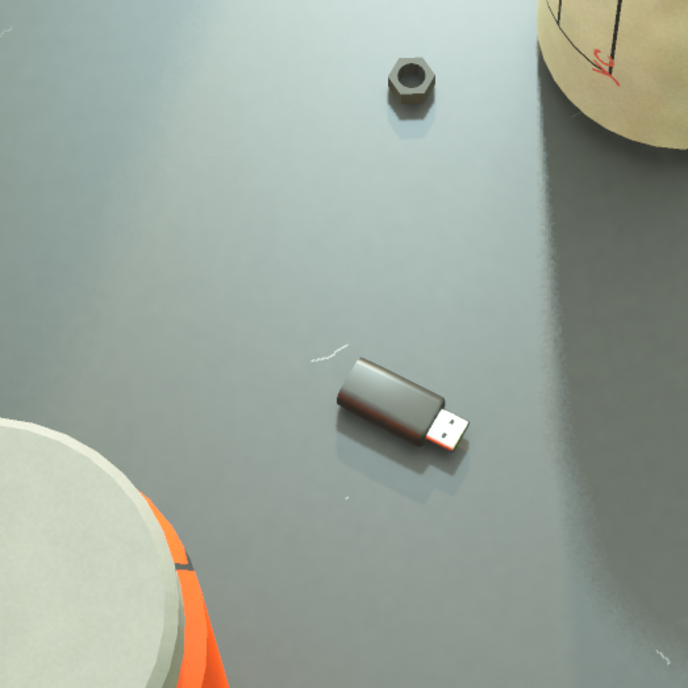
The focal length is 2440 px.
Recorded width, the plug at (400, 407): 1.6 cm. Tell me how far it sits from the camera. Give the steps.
Physical size: about 1.6 cm (given)
Edge pixels: (392, 431), (415, 384)
Size in pixels = sqrt((415 - 392)^2 + (431 - 384)^2) = 52 px
Distance = focal length * physical size / size in pixels = 2440 * 1.6 / 52 = 75.1 cm
